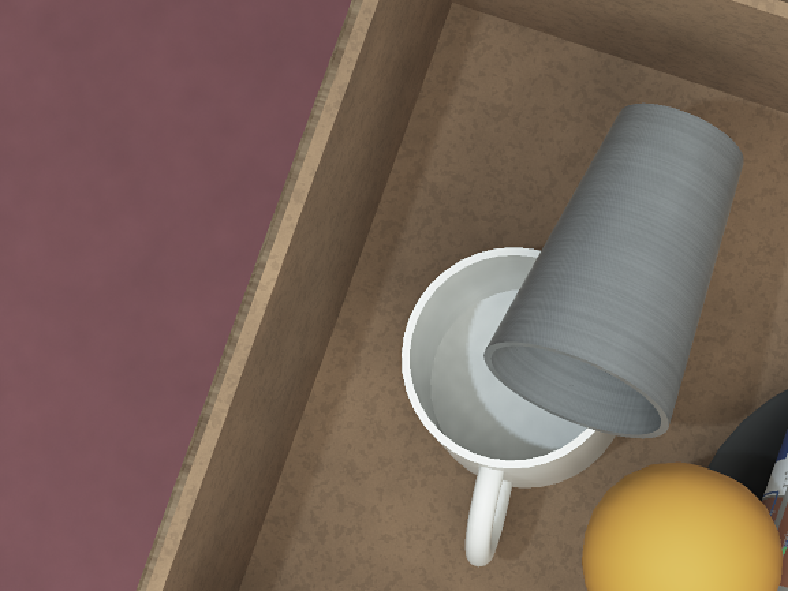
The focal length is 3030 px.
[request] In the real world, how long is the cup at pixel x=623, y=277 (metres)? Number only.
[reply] 0.125
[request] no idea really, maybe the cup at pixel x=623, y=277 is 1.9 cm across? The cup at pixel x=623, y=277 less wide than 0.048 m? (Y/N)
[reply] N.
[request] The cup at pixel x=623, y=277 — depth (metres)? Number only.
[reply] 1.103
